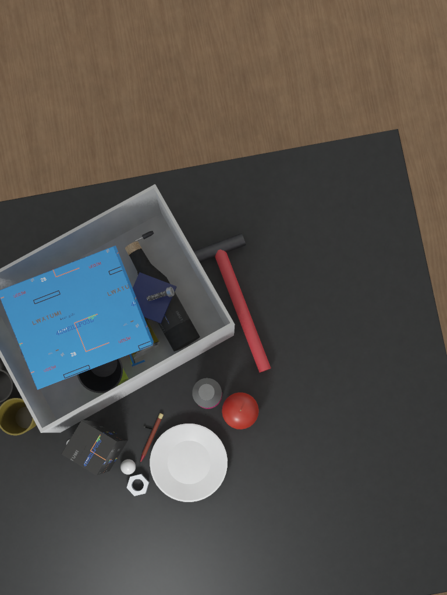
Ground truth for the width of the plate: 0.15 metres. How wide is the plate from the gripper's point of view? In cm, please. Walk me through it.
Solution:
True span: about 15.0 cm (from the question)
There's nothing to calculate: the width is 15.0 cm.
